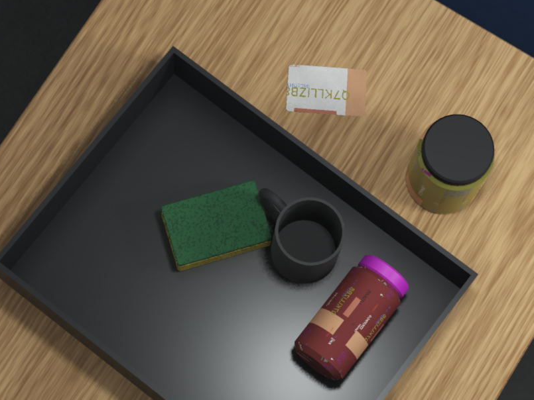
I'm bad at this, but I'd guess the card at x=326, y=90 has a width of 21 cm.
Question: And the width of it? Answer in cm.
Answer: 5 cm

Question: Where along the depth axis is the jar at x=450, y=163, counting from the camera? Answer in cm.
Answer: 187 cm

